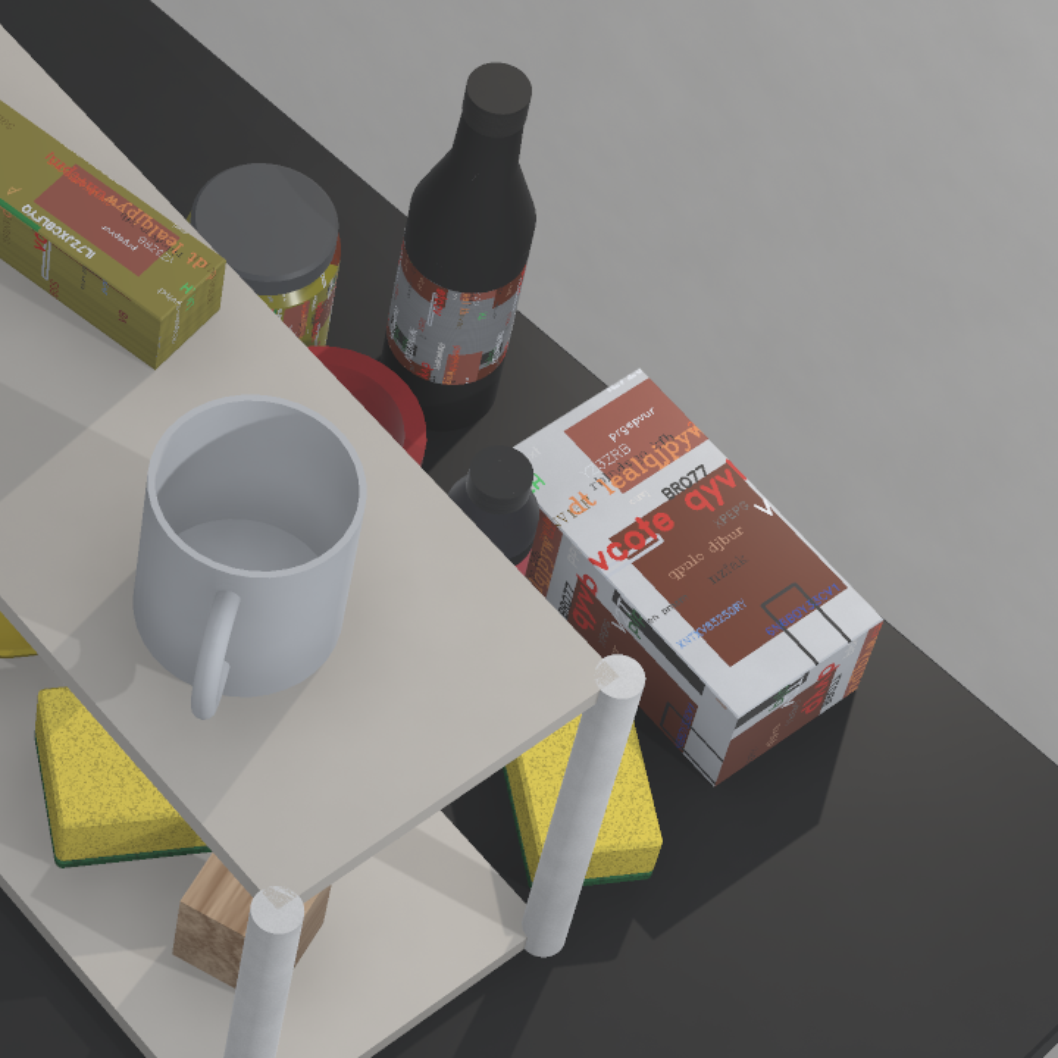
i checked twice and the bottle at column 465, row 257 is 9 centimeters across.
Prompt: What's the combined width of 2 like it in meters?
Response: 0.18

